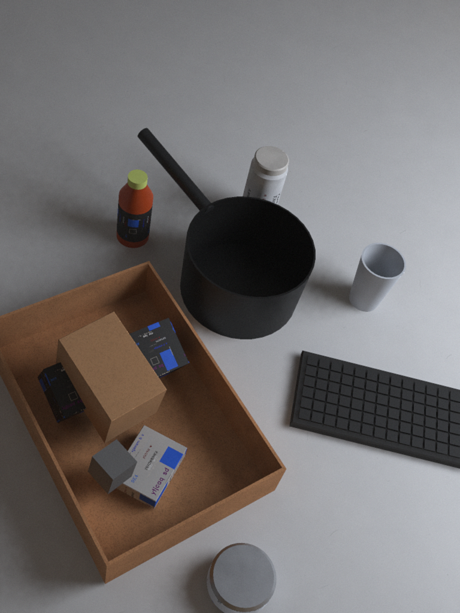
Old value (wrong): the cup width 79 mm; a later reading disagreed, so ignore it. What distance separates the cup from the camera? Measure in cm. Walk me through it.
Real span ~ 6.4 cm
Edges: (358, 264), (390, 289)
Span in pixels = sqrt((390 - 358)**2 + (289 - 264)**2) = 41 px
Focal length ~ 760 px
Depth = focal length * real span / span in pixels = 760 * 6.4 / 41 = 118.6 cm
